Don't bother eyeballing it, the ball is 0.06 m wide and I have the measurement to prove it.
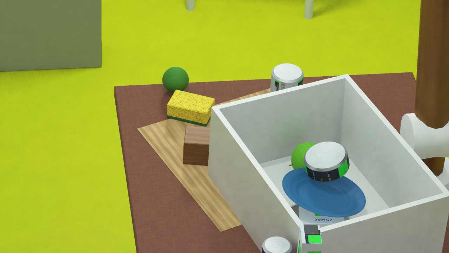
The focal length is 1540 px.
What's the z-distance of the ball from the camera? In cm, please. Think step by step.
Physical span = 6.0 cm (as stated)
Edge pixels: (162, 82), (188, 77)
Span in pixels = sqrt((188 - 162)**2 + (82 - 77)**2) = 26 px
Distance = focal length * physical span / span in pixels = 1540 * 6.0 / 26 = 355.4 cm
